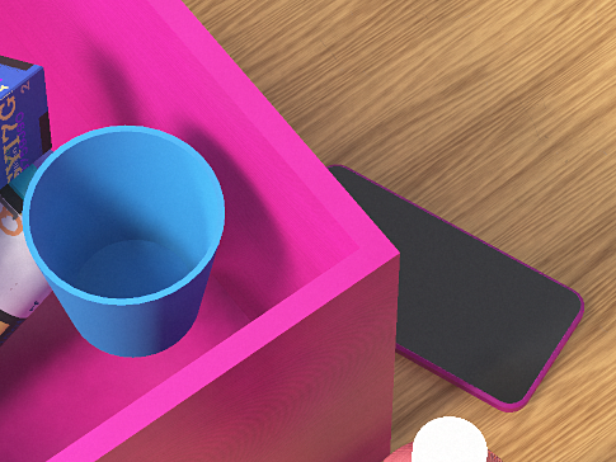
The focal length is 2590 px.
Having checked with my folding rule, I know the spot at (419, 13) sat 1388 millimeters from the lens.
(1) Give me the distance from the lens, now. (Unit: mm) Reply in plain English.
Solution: The range from the camera to the spot at (419, 13) is 1388 millimeters.
